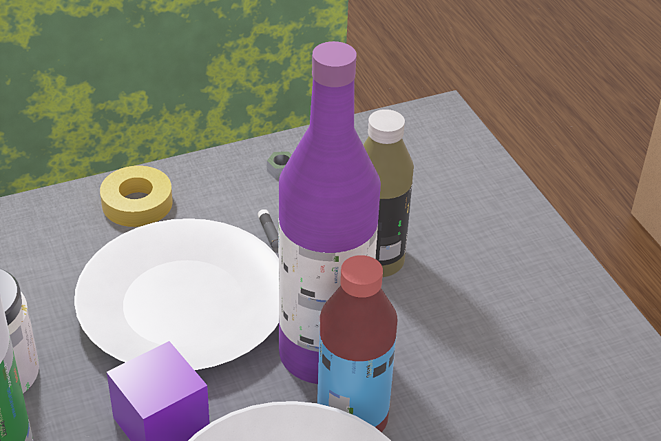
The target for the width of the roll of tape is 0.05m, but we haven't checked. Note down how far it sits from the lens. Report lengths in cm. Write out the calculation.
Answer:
Real size ≈ 6.6 cm
Endpoints: (101, 199), (172, 192)
Size in the image = √((172 - 101)² + (199 - 192)²) = 71 px
Focal length ≈ 1200 px
Depth = focal length · real size / size in the image = 1200 · 6.6 / 71 = 111.5 cm
